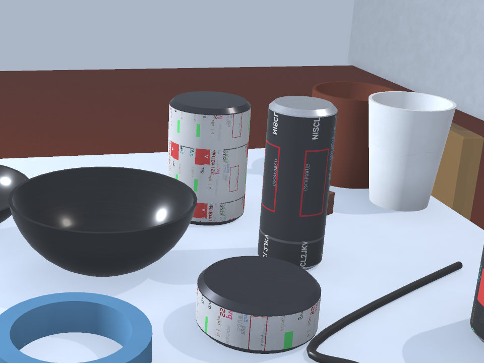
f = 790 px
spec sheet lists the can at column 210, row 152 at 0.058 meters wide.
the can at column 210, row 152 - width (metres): 0.058
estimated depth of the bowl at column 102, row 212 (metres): 0.563
